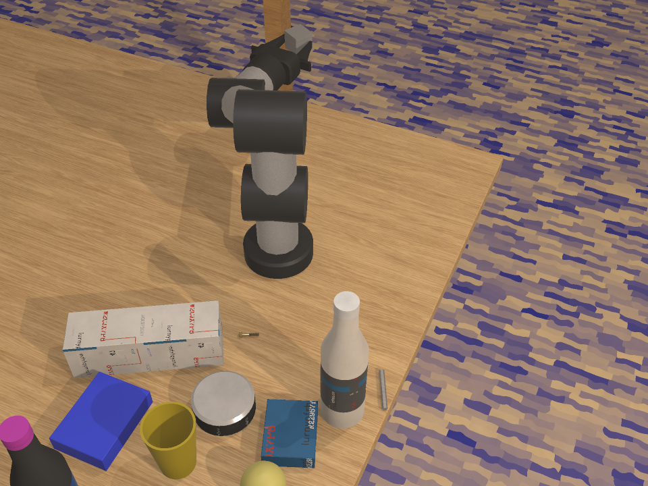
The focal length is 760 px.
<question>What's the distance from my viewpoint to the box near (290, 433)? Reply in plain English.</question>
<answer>The depth at the box near (290, 433) is 97.9 cm.</answer>
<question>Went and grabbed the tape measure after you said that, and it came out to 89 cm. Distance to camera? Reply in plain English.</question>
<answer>The depth at the box near (290, 433) is 89 cm.</answer>
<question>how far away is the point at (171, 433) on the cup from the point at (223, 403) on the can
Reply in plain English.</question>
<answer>The Euclidean distance from the point at (223, 403) on the can to the point at (171, 433) on the cup measures 7 cm.</answer>
